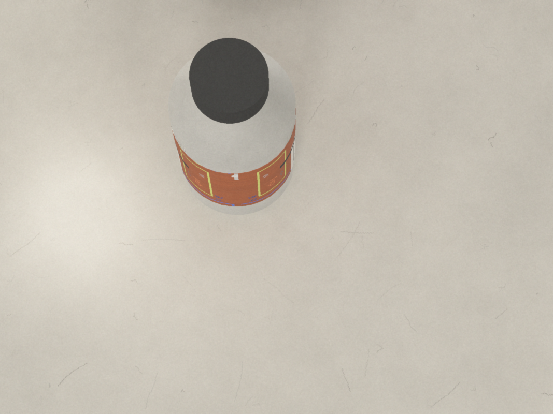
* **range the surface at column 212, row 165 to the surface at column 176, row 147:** 1.2 inches
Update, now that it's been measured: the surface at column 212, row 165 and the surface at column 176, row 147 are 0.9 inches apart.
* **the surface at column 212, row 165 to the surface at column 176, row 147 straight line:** 0.9 inches
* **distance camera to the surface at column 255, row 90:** 16 inches
